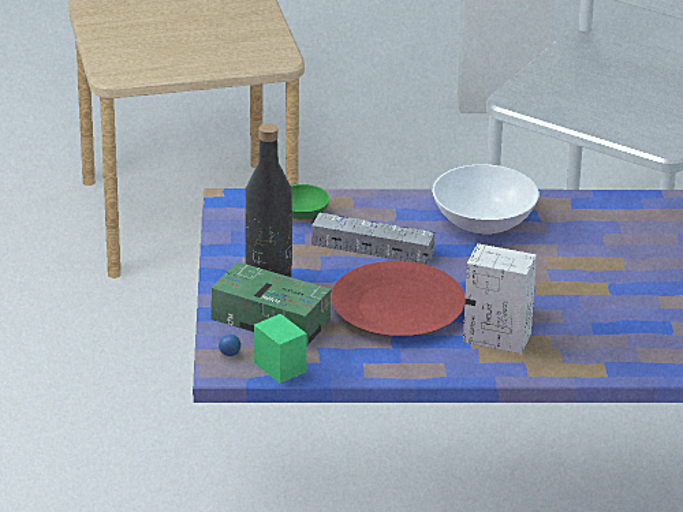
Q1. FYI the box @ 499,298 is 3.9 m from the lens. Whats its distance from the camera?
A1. 3.9 m.

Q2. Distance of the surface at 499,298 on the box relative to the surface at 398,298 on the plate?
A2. 0.23 m.

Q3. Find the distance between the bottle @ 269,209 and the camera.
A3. 3.97 m.

